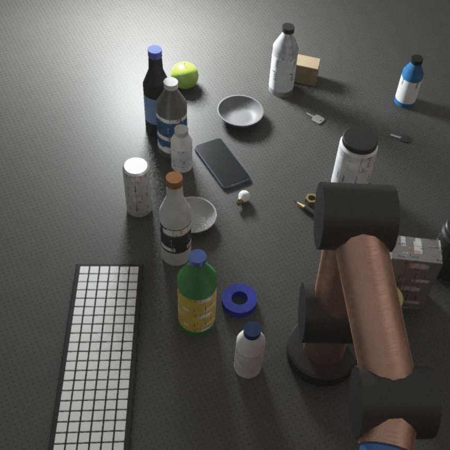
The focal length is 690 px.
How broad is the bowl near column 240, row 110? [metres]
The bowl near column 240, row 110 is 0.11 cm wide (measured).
I think there's been a mix-up: it looks like 0.11 m, not 0.11 cm.
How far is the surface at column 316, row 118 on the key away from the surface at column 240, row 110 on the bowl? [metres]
0.19 m
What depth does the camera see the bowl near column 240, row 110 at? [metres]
1.73 m
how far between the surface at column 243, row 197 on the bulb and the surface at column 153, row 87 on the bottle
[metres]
0.31 m
